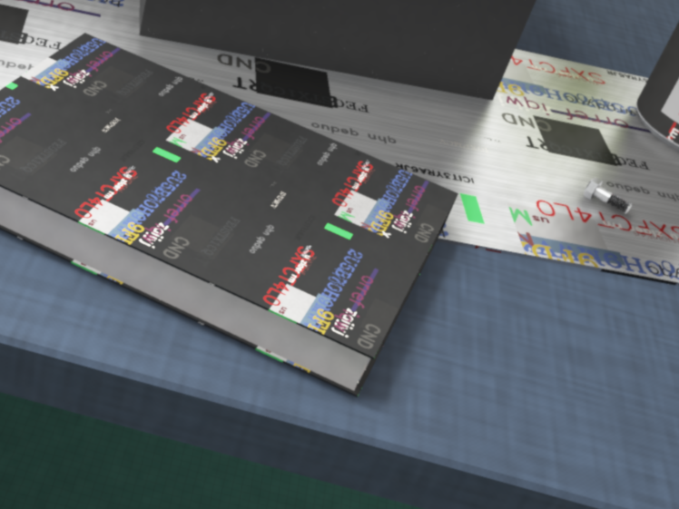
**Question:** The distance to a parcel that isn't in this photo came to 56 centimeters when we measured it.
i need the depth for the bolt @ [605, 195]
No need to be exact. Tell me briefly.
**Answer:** 56 centimeters from the camera.

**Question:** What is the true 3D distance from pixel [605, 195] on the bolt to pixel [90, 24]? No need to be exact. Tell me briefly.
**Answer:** Roughly 28 centimeters.

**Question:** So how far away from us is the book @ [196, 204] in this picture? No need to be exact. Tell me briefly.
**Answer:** Somewhere near 43 centimeters.

